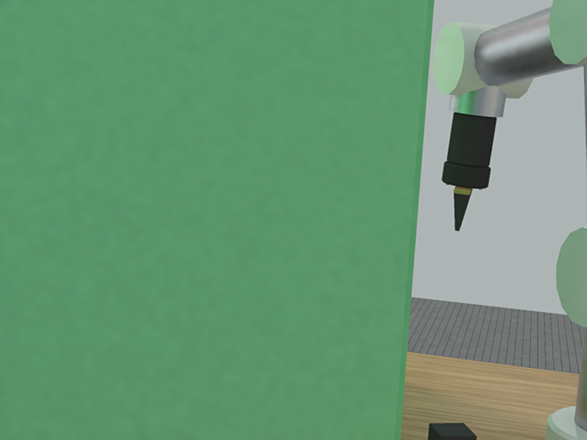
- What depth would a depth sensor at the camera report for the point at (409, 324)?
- 493.9 centimetres.
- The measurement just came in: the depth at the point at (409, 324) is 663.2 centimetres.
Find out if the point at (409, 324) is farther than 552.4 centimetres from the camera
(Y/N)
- Y.
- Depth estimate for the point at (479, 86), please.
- 154 centimetres.
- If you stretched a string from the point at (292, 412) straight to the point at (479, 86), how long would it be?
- 74 centimetres.
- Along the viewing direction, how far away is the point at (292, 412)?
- 106.8 centimetres.
